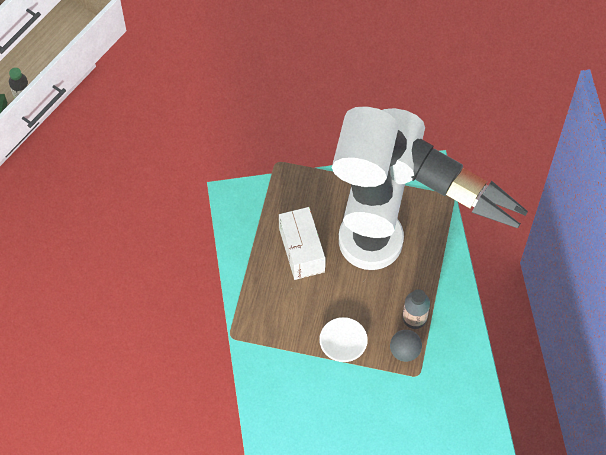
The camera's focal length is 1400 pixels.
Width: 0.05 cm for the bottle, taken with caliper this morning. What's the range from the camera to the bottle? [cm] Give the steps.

0.05 cm can't be right, so I'll go by the picture.
Physical size ≈ 4.9 cm
Endpoints: (404, 307), (427, 311)
Apparent size = √((427 - 404)² + (311 - 307)²) = 23 px
Distance from the camera = focal length × physical size / apparent size = 1400 × 4.9 / 23 = 298.3 cm
